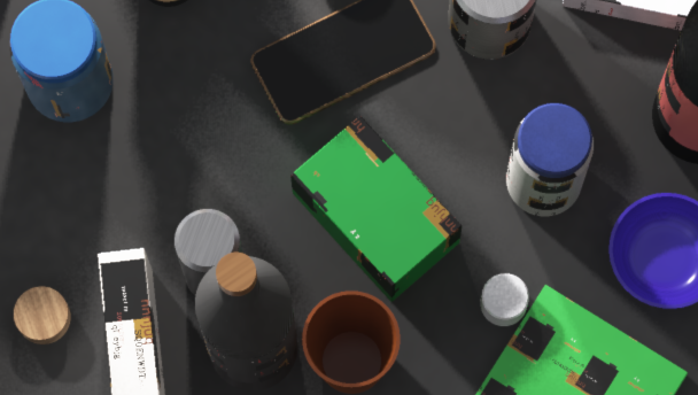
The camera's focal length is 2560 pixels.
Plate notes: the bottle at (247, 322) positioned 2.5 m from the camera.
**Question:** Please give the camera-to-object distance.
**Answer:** 2.5 m

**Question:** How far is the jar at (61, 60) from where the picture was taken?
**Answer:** 2.69 m

